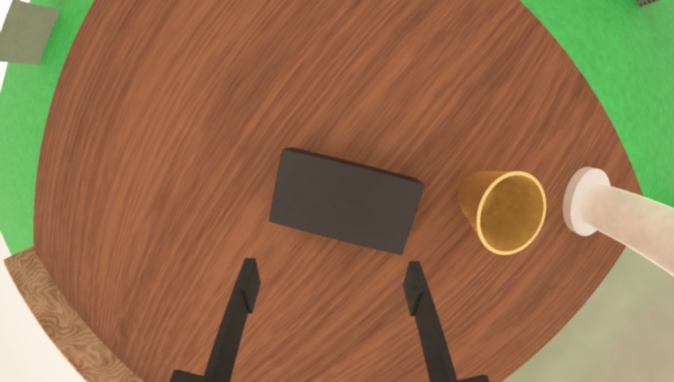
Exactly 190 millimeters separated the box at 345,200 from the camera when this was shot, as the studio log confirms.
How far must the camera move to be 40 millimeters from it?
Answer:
150 millimeters
